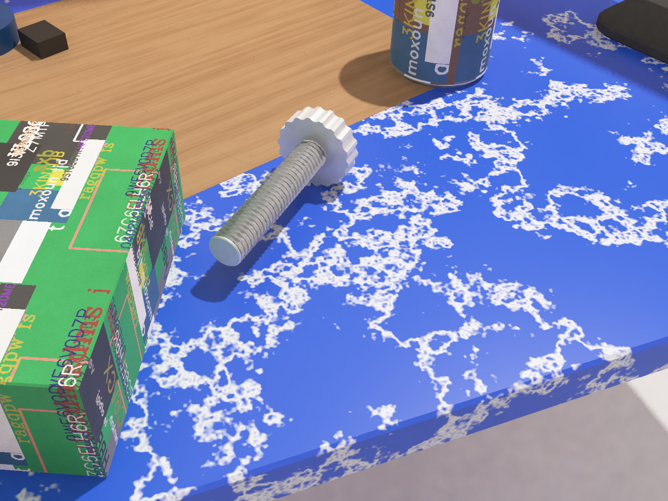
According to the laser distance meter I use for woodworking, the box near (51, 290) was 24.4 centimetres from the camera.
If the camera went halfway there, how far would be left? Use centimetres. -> 12.2 centimetres.
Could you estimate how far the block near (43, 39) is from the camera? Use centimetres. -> 44.2 centimetres.
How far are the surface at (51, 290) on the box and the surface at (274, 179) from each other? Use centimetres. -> 11.5 centimetres.
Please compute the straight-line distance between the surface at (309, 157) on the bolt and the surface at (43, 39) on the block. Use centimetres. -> 20.3 centimetres.
